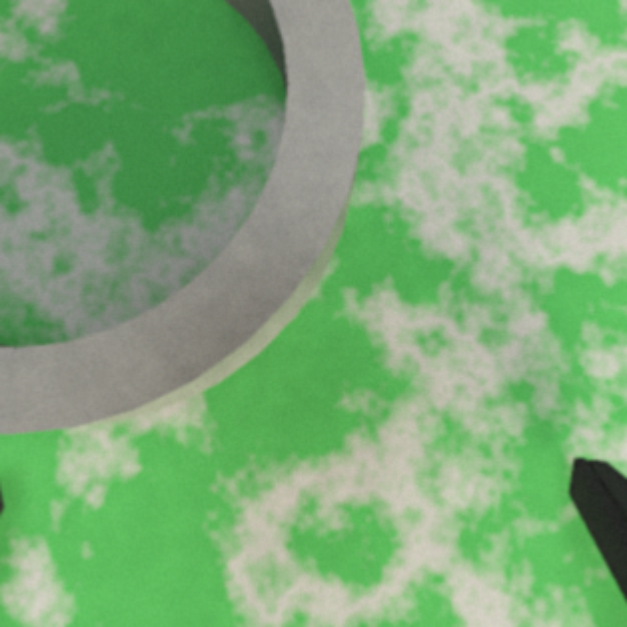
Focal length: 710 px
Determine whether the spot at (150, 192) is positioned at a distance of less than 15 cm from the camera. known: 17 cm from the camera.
no

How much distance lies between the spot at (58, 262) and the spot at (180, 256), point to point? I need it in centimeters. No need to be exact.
Straight line: 3 cm.

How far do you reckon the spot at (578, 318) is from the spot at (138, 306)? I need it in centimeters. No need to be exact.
I get 10 cm.

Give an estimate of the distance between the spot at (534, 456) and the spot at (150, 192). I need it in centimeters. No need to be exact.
I get 11 cm.

